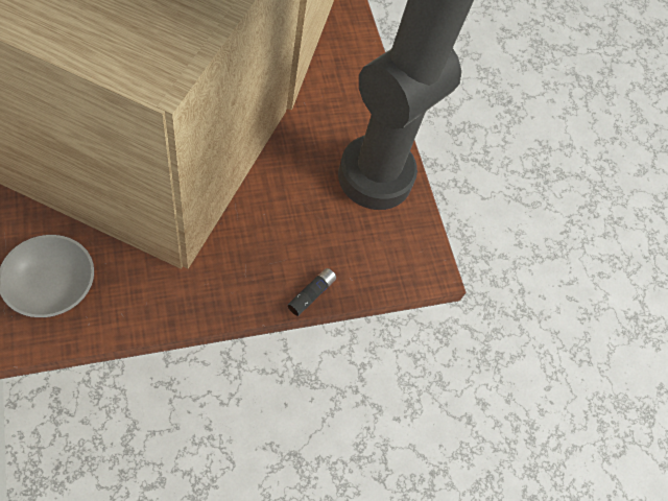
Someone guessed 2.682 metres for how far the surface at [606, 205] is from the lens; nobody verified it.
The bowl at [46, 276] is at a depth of 0.783 metres.
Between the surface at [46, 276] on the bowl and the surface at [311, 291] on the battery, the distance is 0.296 metres.
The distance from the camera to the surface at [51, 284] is 0.78 metres.
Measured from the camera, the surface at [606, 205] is 1.97 metres away.
